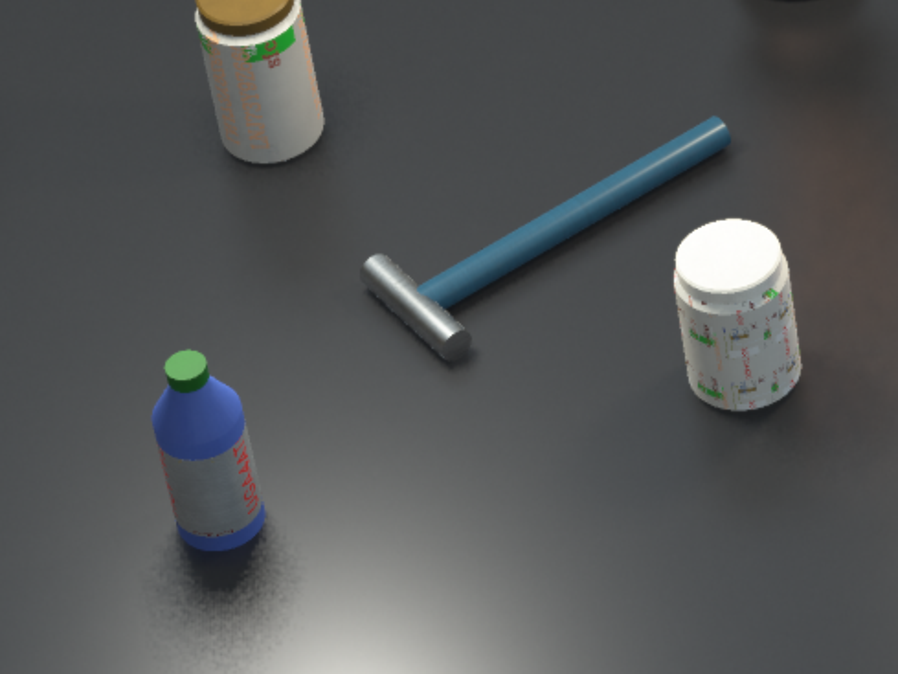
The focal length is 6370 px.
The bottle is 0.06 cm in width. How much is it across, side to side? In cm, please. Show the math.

0.06 cm can't be right, so I'll go by the picture.
Distance ~ 455.2 cm
Endpoints: (162, 460), (248, 440)
Size in pixels = sqrt((248 - 162)**2 + (460 - 440)**2) = 88 px
Actual size = distance * size in pixels / focal length = 455.2 * 88 / 6370 = 6.3 cm
